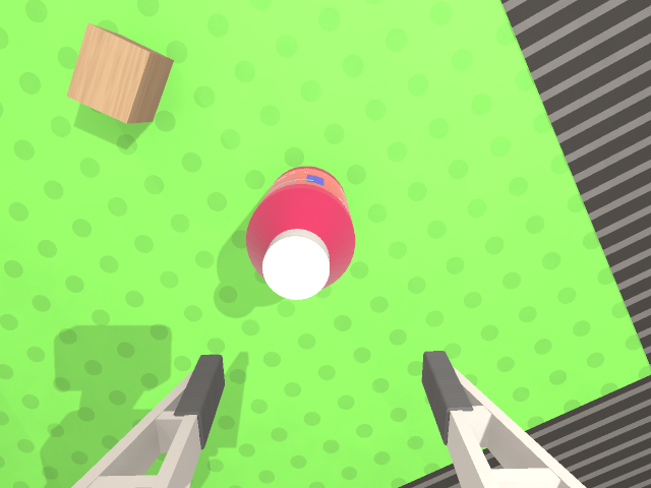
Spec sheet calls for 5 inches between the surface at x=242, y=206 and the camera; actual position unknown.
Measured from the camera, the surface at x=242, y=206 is 13 inches away.
